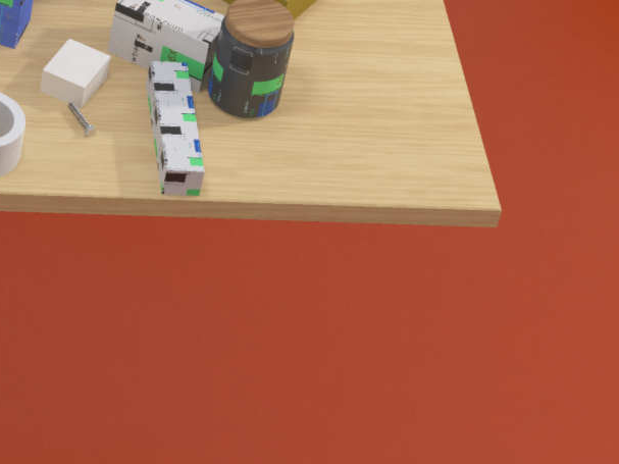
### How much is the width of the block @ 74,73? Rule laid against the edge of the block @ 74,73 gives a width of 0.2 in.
That 0.2 in doesn't fit this picture. I'd estimate 0.2 feet.

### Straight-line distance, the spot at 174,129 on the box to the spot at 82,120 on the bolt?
0.4 feet

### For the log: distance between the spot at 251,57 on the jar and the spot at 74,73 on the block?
0.7 feet

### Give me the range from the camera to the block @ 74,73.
11.9 feet

